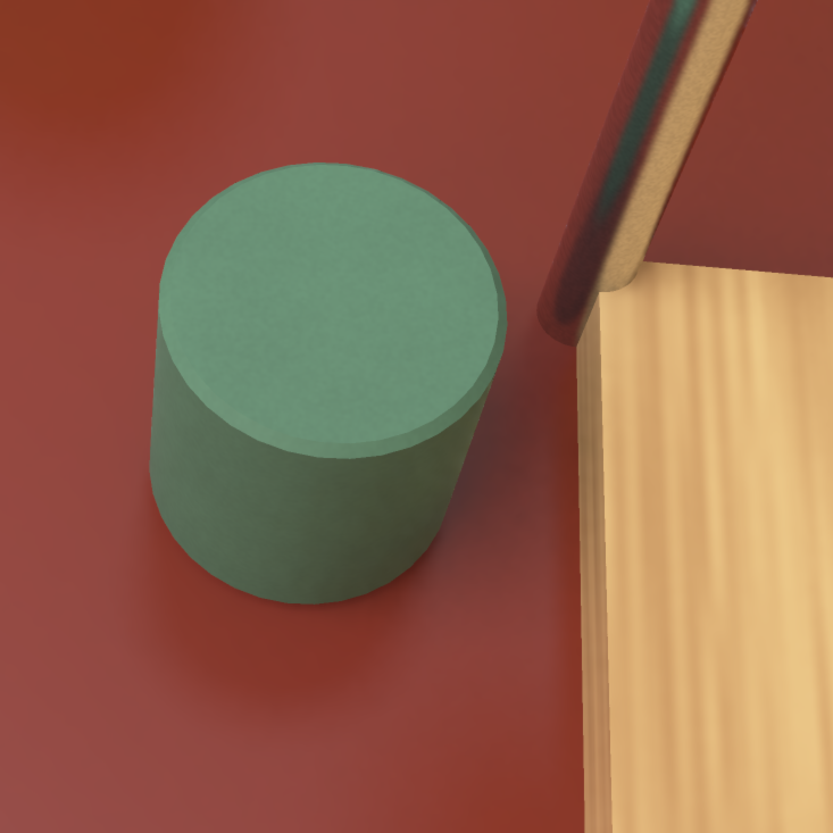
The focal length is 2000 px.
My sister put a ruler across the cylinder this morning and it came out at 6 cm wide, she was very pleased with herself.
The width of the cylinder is 6 cm.
